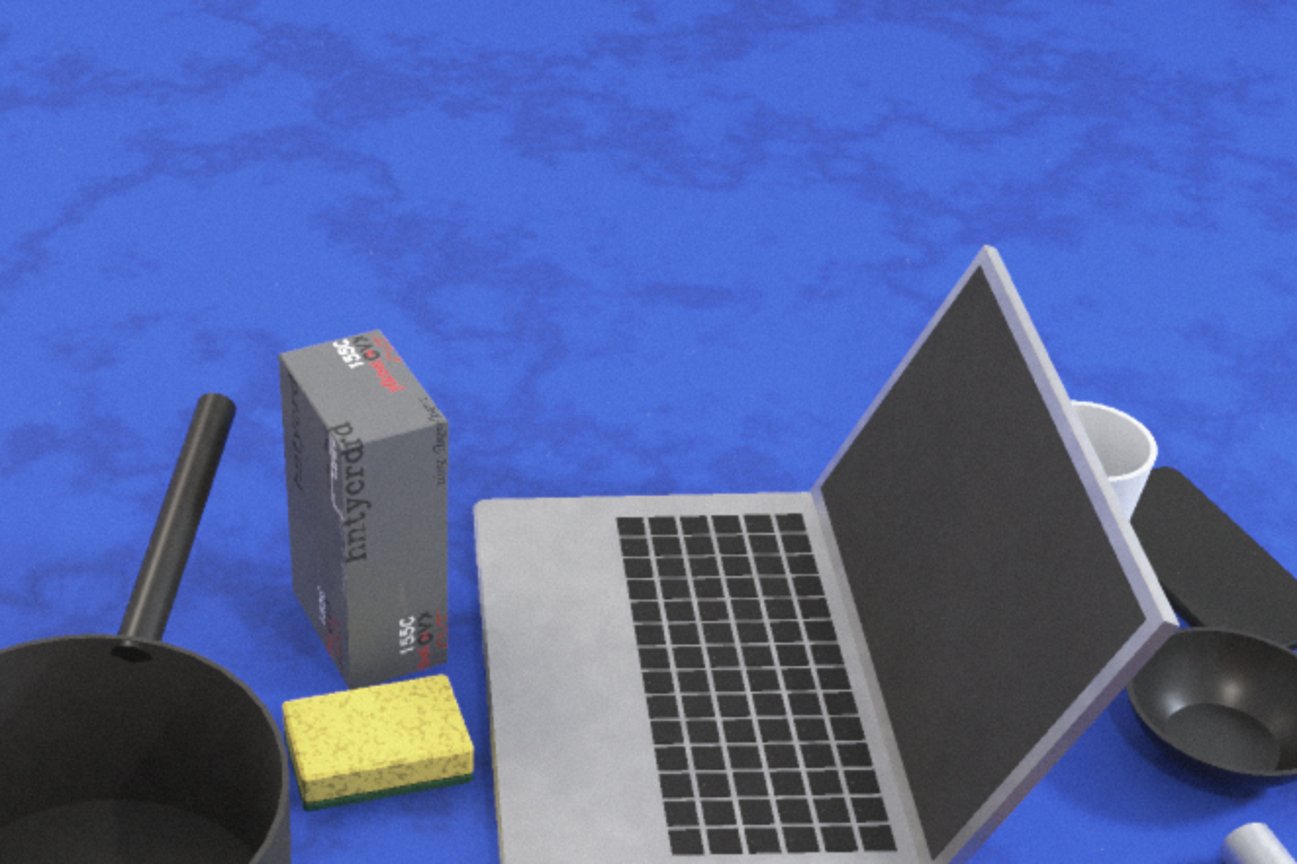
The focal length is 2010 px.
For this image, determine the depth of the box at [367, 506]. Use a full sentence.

Seen from the camera, the box at [367, 506] lies at a depth of 103.6 centimetres.

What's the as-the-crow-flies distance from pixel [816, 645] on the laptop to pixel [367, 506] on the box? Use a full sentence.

The vector from pixel [816, 645] on the laptop to pixel [367, 506] on the box has a length of 27.1 centimetres.

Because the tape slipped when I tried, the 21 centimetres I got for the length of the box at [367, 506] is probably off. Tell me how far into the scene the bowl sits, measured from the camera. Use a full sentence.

The range from the camera to the bowl is 107.8 centimetres.

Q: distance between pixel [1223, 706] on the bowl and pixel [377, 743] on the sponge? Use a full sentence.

Between pixel [1223, 706] on the bowl and pixel [377, 743] on the sponge, the distance is 45.6 centimetres.

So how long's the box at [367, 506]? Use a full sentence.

The overall length of the box at [367, 506] works out to 19.3 centimetres.

